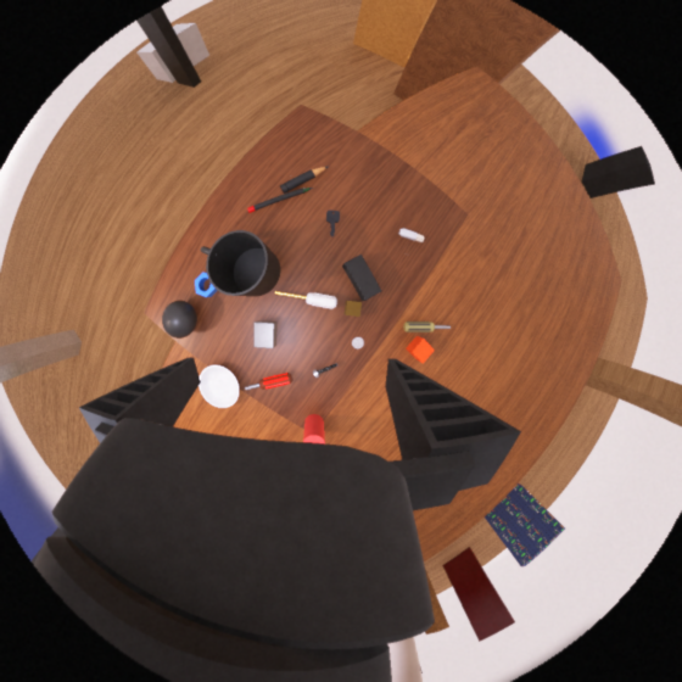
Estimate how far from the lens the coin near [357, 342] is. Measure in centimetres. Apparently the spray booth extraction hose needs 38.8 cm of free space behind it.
41.4
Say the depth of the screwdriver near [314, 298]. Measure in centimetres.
37.7
